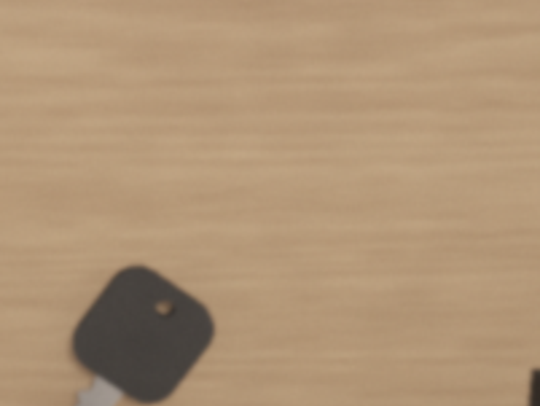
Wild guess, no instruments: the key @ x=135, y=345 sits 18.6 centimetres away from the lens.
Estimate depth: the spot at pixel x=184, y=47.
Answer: 19.2 centimetres
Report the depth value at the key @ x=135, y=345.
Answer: 20.5 centimetres
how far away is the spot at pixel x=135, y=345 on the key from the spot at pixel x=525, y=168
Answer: 9.5 centimetres
